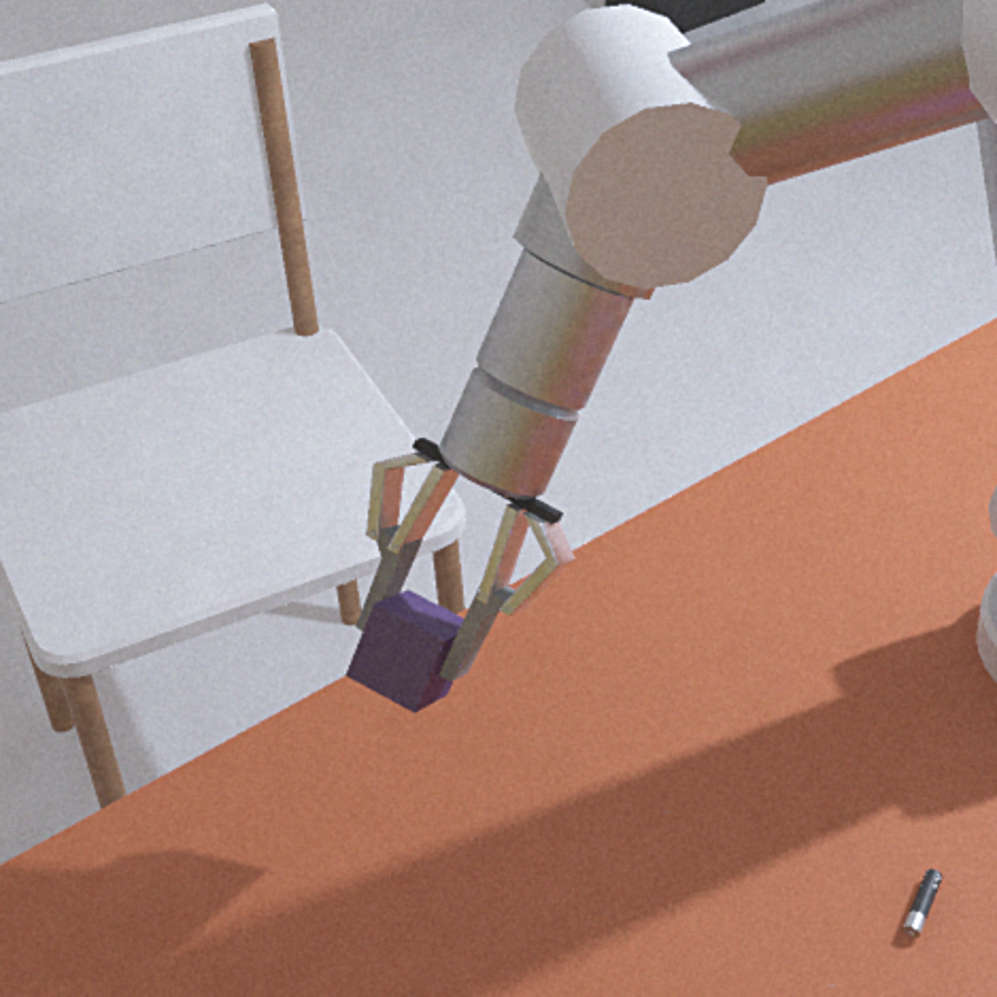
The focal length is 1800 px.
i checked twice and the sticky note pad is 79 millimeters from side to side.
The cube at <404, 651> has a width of 48 millimeters.
